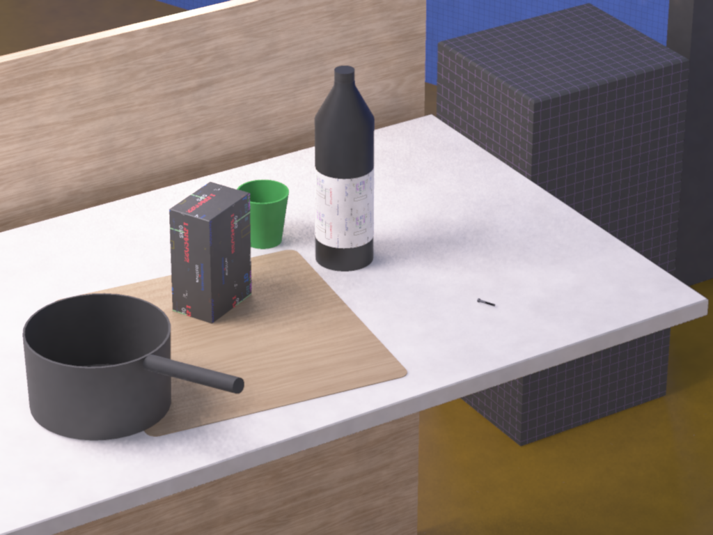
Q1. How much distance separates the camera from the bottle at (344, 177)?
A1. Approximately 3.85 metres.

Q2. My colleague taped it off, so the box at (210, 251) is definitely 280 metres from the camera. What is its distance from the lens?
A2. 280 metres can't be right. It looks like about 3.73 metres.

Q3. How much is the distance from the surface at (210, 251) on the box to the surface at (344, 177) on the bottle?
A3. Around 0.25 metres, point to point.

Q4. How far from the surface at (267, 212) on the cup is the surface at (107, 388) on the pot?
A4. The distance is about 0.56 metres.

